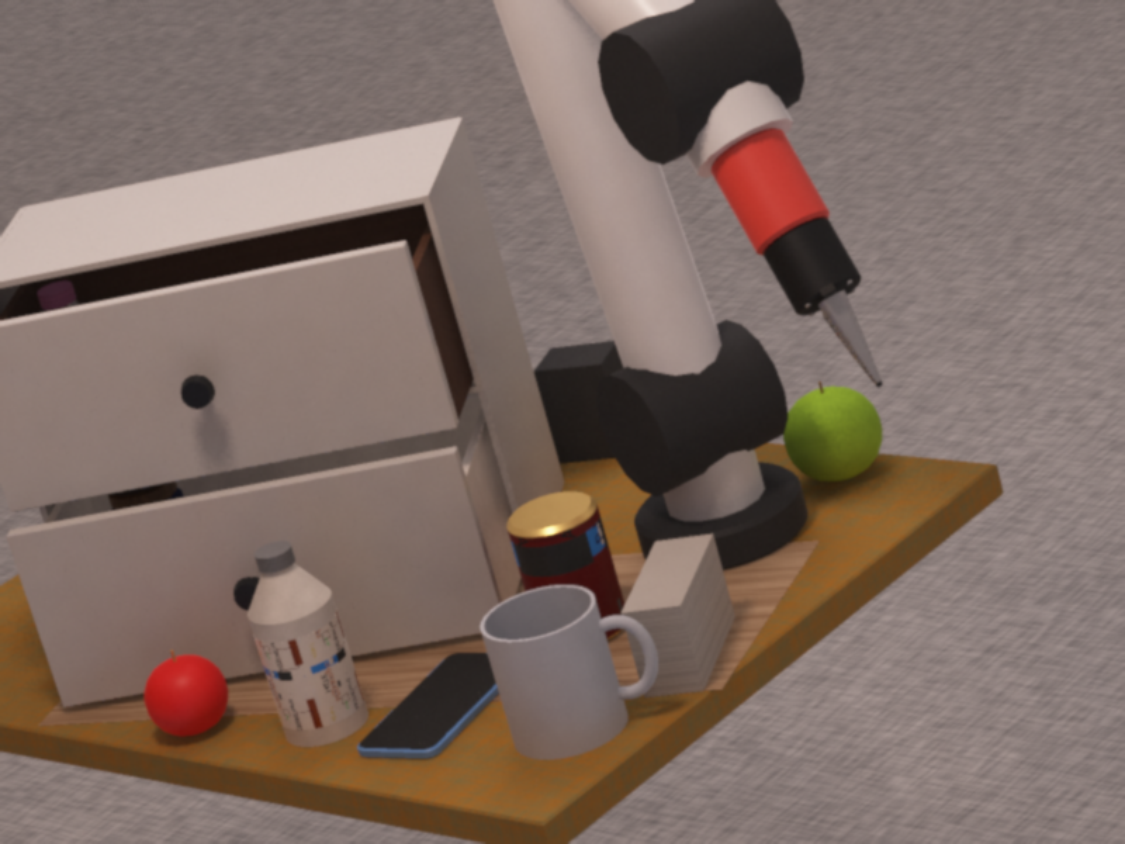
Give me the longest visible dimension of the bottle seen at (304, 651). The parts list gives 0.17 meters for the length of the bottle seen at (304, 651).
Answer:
0.17 meters.
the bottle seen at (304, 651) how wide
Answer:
0.07 meters.
